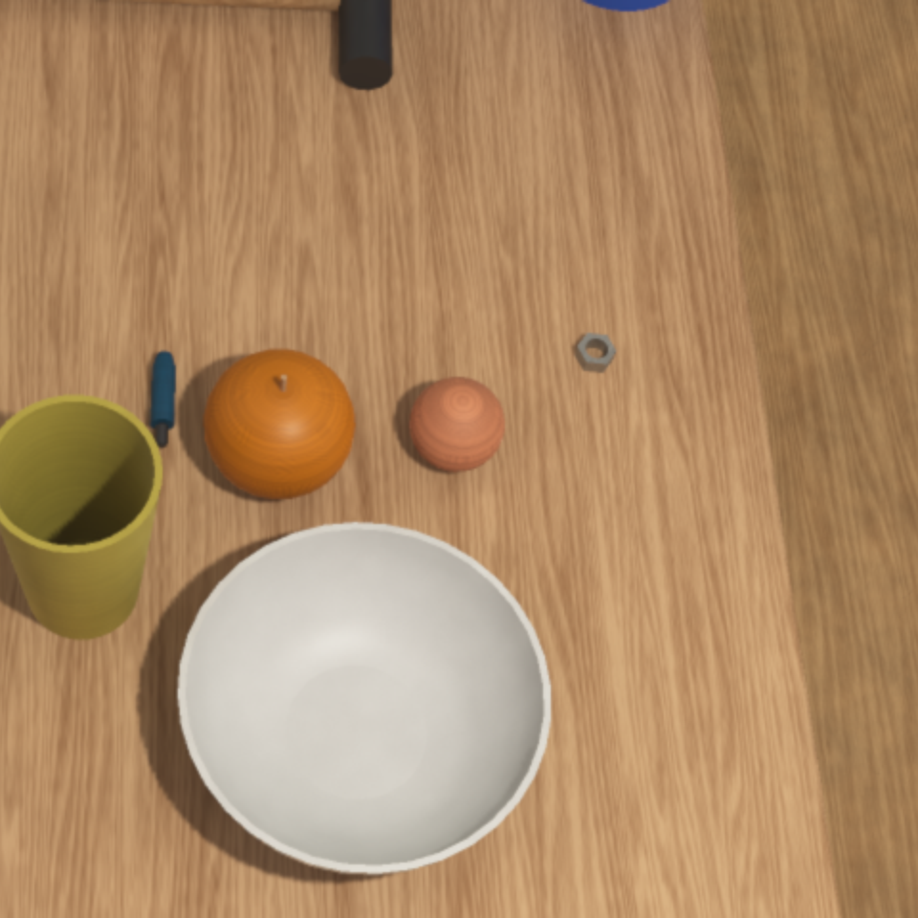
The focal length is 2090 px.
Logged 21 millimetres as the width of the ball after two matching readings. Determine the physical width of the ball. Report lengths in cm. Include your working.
Physical size = 2.1 cm (given)
There's nothing to calculate: the width is 2.1 cm.
